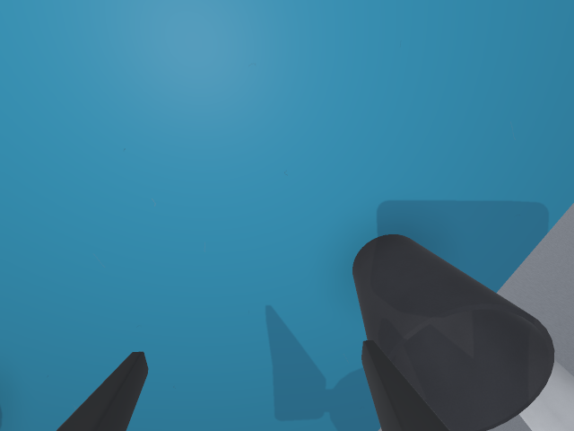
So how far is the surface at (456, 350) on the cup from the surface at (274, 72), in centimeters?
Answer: 23 cm
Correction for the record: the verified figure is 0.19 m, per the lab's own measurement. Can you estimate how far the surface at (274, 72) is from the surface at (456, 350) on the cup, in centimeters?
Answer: 19 cm
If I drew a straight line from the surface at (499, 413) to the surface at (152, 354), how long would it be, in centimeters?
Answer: 22.8 cm
